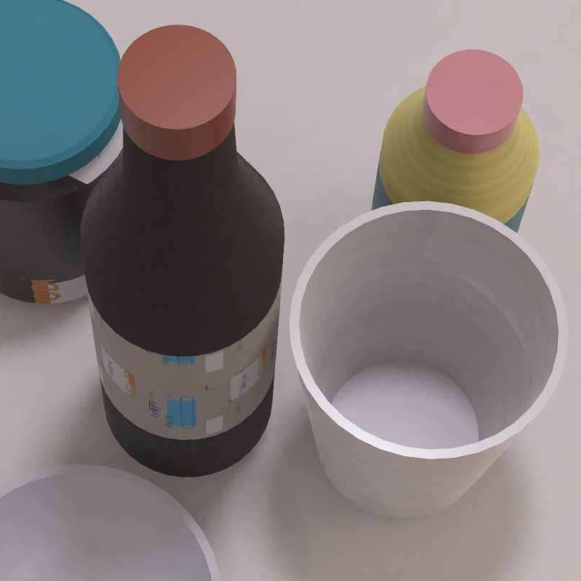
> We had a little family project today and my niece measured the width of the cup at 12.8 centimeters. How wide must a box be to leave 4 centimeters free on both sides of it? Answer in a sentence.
That comes to 20.8 centimeters.
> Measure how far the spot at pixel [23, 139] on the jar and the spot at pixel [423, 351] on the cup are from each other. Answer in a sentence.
The 3D distance between the spot at pixel [23, 139] on the jar and the spot at pixel [423, 351] on the cup comes to 21.7 centimeters.
